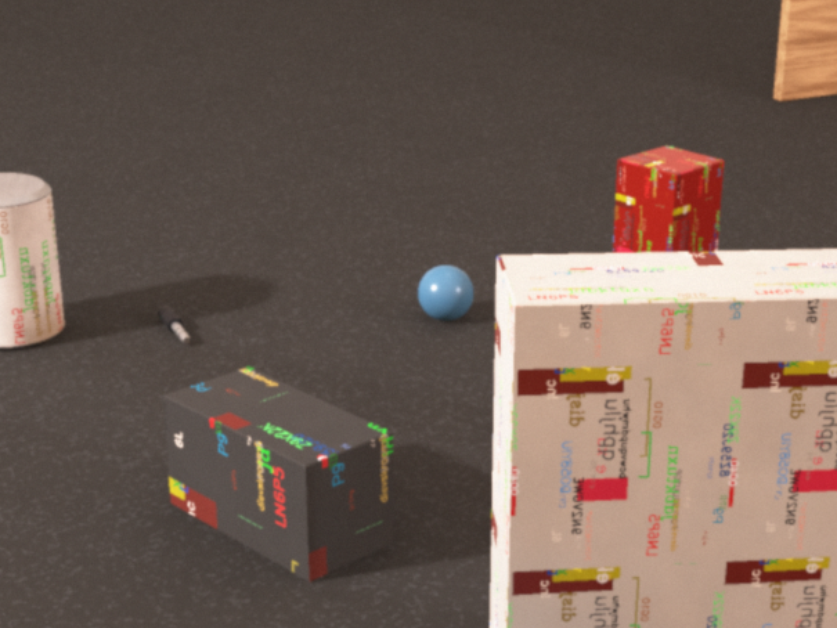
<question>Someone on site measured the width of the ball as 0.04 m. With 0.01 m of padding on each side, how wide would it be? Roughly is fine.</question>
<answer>0.06 m</answer>
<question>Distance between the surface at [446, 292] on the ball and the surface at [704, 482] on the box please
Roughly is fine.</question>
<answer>about 0.55 m</answer>
